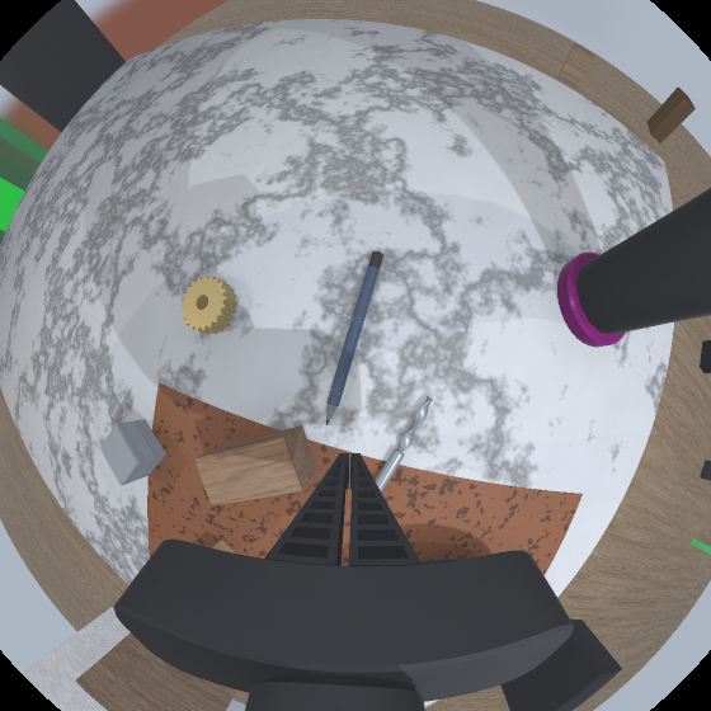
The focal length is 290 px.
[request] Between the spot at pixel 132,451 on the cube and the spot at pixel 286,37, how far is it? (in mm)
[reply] 682 mm
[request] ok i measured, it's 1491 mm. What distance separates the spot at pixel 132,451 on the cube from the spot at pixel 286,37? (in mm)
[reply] 1491 mm
